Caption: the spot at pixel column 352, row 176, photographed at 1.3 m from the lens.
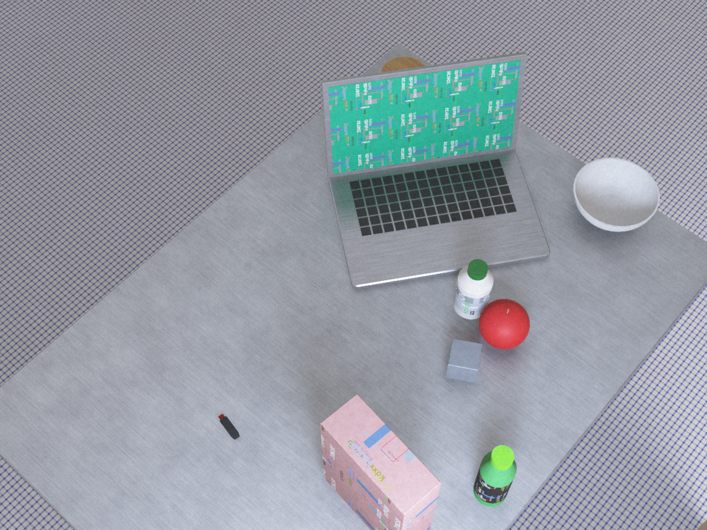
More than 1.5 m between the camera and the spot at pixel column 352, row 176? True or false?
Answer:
false
